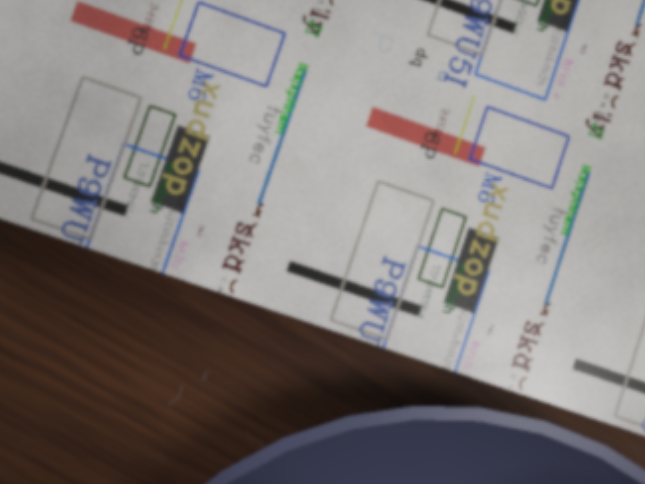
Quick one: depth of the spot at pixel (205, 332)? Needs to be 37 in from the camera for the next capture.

Its depth is about 6.7 in.

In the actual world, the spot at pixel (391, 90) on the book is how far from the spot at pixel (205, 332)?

It's about 3.3 in.

